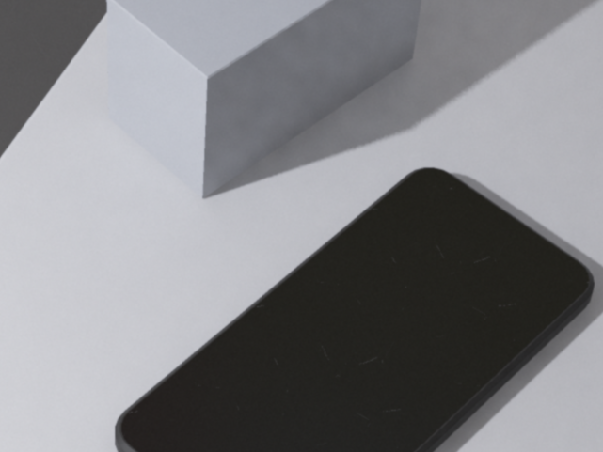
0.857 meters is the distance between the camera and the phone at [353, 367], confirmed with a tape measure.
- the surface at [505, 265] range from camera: 0.897 meters
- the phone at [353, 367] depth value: 0.857 meters
